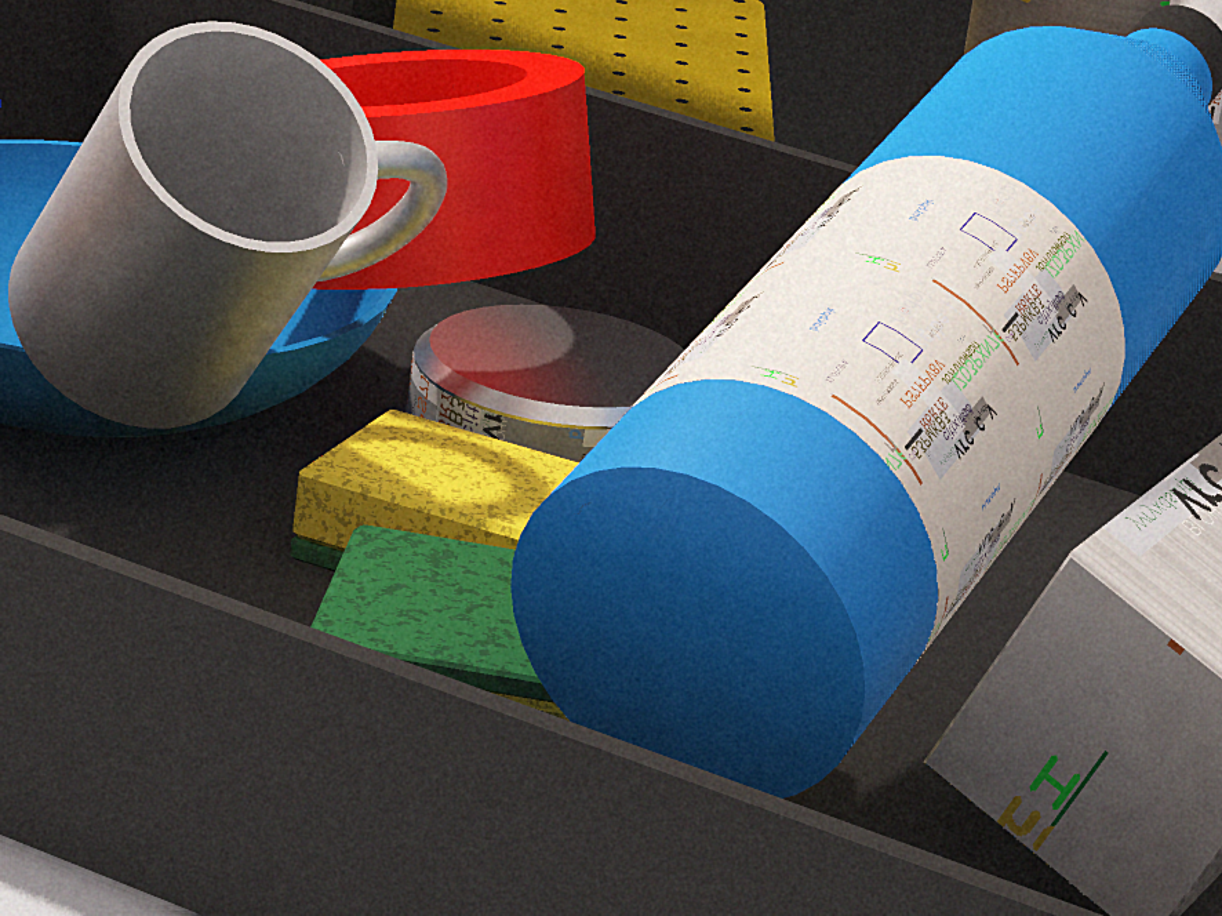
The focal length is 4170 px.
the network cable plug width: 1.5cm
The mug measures 6.9cm across.
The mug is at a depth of 105.2cm.
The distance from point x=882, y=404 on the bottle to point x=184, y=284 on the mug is 20.7cm.
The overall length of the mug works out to 11.2cm.
